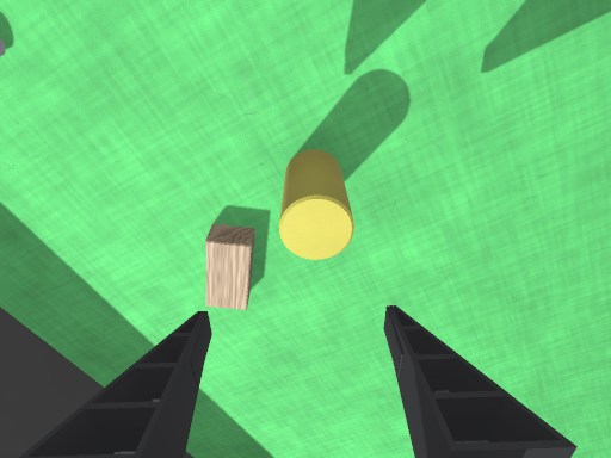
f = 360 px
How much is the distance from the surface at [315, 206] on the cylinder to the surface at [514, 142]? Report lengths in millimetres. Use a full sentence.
Going straight from the surface at [315, 206] on the cylinder to the surface at [514, 142] covers 147 millimeters.
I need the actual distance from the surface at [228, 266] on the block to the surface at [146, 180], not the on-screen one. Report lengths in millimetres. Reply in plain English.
Straight-line distance, the surface at [228, 266] on the block to the surface at [146, 180]: 80 millimeters.
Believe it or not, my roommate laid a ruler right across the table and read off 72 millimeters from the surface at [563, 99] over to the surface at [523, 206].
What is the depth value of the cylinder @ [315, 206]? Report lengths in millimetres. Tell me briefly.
The camera is separated from the cylinder @ [315, 206] by 172 millimeters.
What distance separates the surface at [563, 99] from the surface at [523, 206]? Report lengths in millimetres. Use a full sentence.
Between the surface at [563, 99] and the surface at [523, 206], the distance is 72 millimeters.
